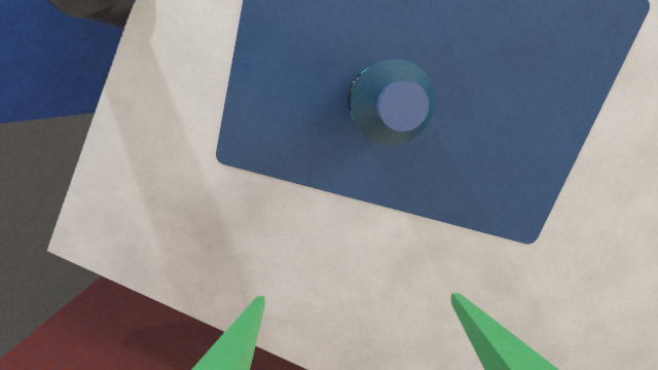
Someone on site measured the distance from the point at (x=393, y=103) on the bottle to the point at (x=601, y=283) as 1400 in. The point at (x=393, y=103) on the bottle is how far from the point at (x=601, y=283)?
Roughly 14 in. The 1400 in figure must have the wrong number or unit.
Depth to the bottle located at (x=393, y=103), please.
8 in
